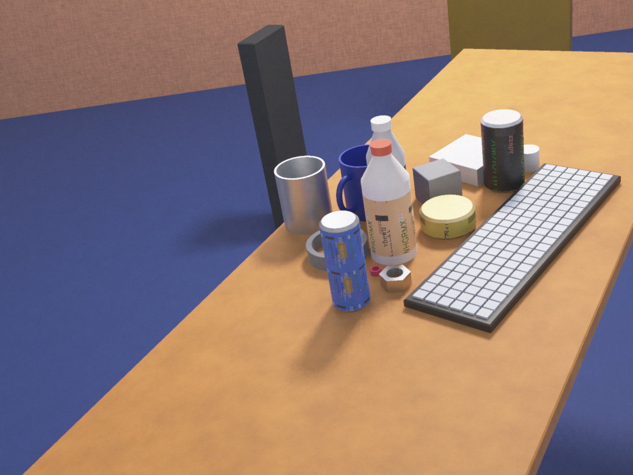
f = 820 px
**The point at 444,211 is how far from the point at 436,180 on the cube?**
Roughly 7.3 centimetres

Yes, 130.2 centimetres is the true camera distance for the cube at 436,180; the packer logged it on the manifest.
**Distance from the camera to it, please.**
130.2 centimetres

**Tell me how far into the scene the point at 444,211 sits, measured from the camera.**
Roughly 125 centimetres

